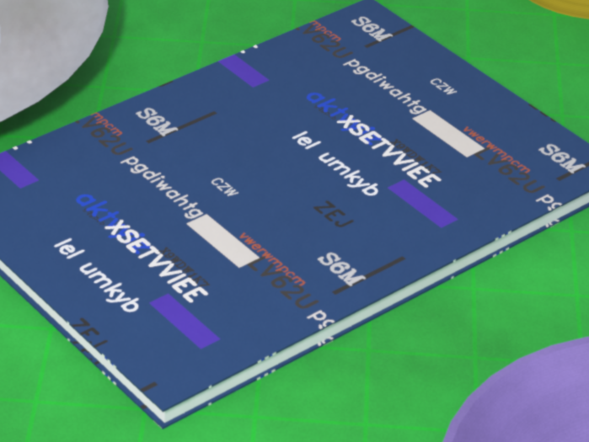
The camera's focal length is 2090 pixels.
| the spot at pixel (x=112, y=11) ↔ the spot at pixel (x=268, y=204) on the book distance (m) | 0.164 |
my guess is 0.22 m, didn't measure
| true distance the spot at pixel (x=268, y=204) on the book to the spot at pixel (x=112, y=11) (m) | 0.164 |
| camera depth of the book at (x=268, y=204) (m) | 0.812 |
